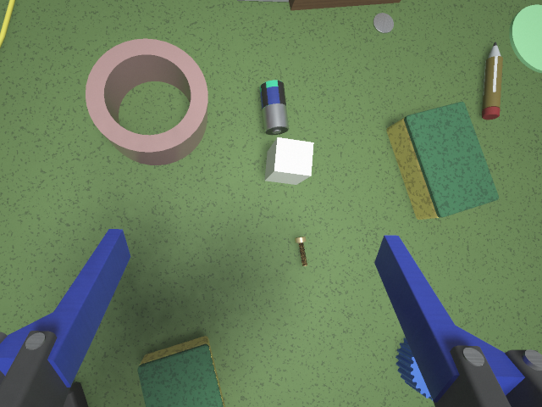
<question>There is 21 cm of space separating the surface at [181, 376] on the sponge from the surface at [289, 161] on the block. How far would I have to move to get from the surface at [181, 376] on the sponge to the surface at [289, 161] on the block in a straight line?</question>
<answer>21 cm</answer>
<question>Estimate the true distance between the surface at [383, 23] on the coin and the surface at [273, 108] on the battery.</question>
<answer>about 18.5 cm</answer>
